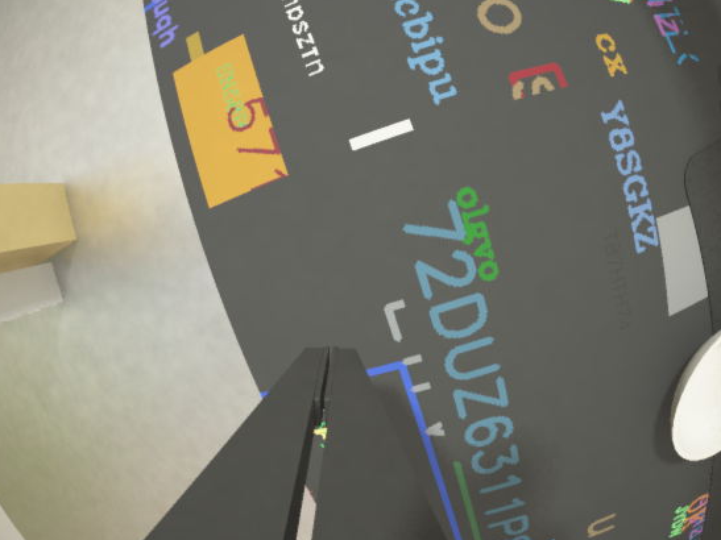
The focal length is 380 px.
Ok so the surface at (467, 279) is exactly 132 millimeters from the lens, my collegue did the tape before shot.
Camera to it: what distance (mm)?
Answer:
132
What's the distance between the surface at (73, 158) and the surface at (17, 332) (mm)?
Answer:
806
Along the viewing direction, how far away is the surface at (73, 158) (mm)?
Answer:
880
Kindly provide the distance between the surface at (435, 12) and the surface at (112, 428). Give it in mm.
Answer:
1452
